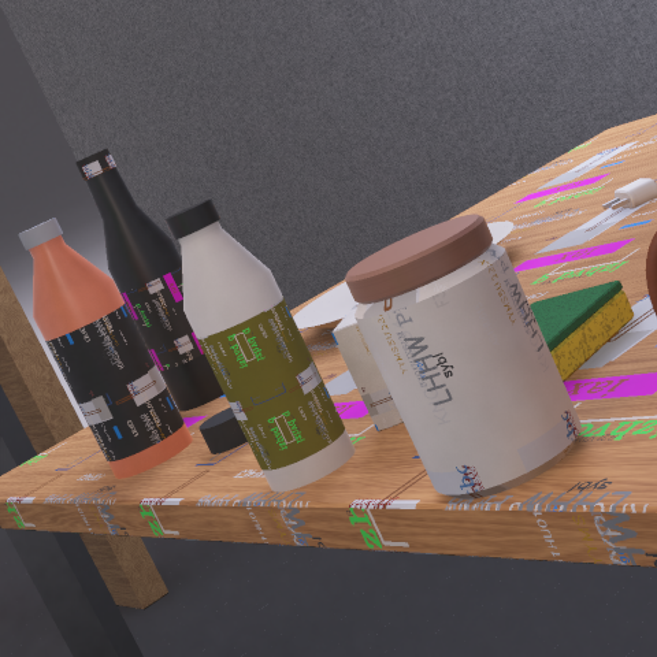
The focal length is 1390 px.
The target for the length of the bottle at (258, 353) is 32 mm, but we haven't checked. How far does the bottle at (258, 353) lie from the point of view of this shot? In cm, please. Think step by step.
True size ~ 17.4 cm
Edges: (187, 209), (317, 477)
Apparent size = sqrt((317 - 187)**2 + (477 - 209)**2) = 298 px
Depth = focal length * true size / apparent size = 1390 * 17.4 / 298 = 81.2 cm
